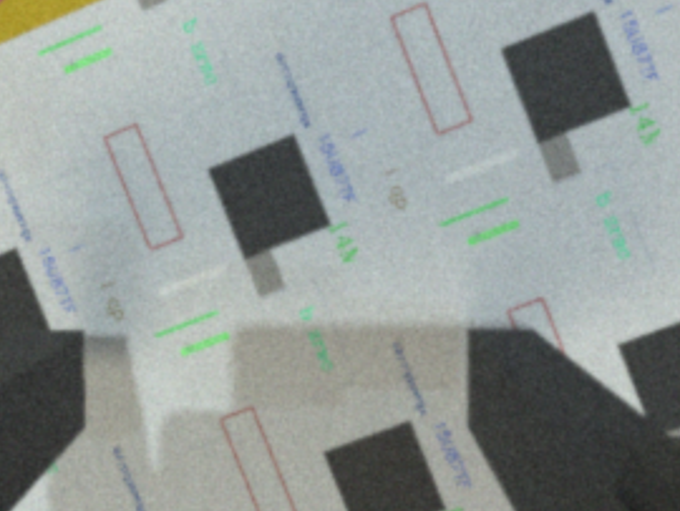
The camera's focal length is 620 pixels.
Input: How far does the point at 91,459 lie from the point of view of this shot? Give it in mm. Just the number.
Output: 165
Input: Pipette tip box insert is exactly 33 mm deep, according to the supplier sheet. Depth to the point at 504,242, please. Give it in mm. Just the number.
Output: 154
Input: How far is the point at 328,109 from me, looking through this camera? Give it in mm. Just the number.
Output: 149
